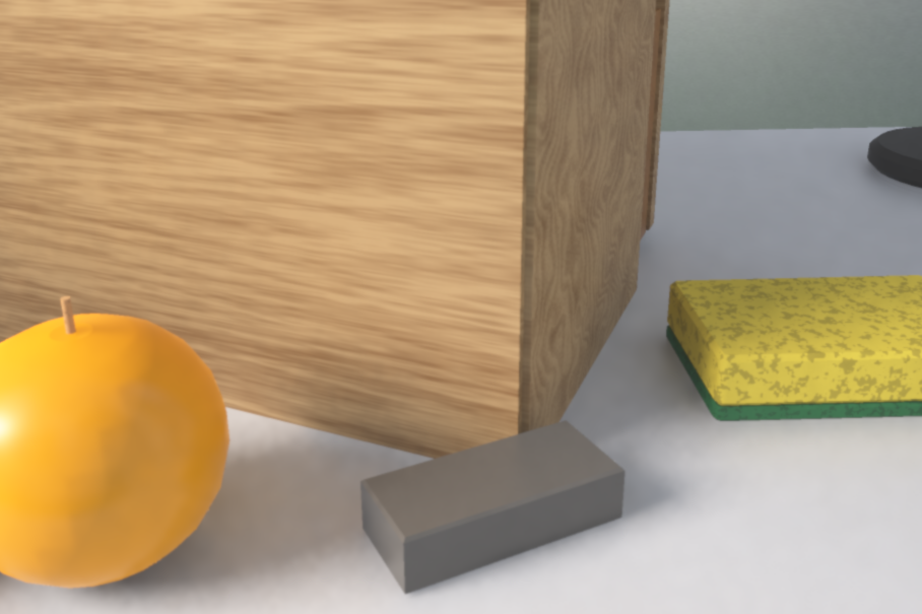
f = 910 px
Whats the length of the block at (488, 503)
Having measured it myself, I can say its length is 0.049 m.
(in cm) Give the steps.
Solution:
Actual size ≈ 4.9 cm, as given
There's nothing to calculate: the length is 4.9 cm.
